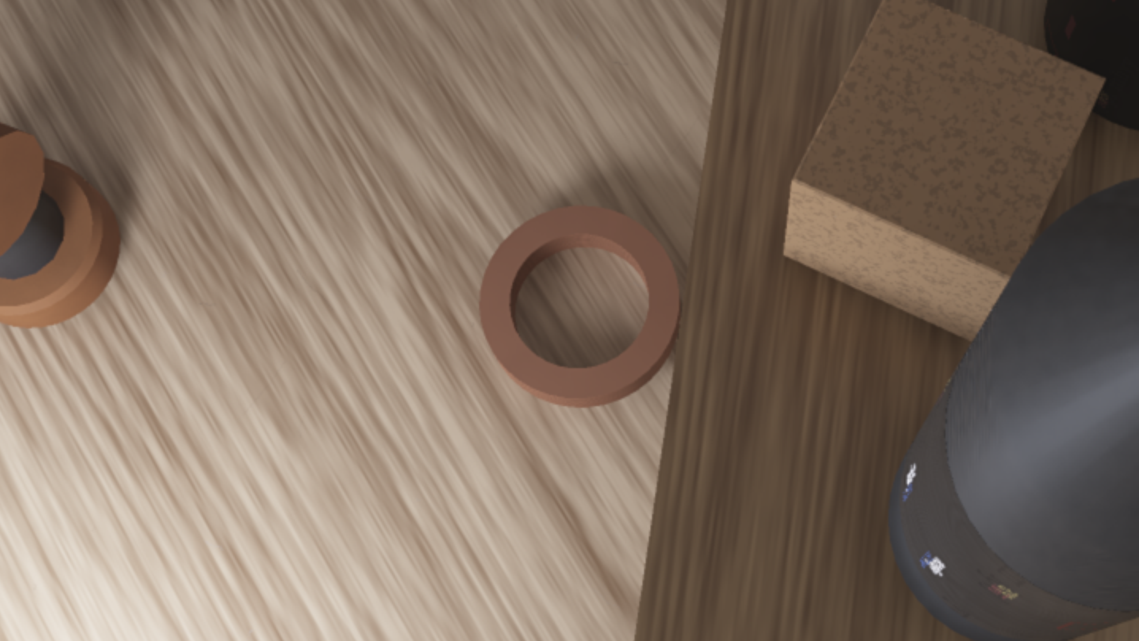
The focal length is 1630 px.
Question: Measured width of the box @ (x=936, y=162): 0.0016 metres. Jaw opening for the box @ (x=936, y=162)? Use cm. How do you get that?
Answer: 0.0016 metres can't be right, so I'll go by the picture.
Distance ≈ 51.6 cm
Edges: (827, 112), (1043, 212)
Size in the image = √((1043 − 827)² + (212 − 112)²) = 238 px
Actual size = distance × size in the image / focal length = 51.6 × 238 / 1630 = 7.5 cm
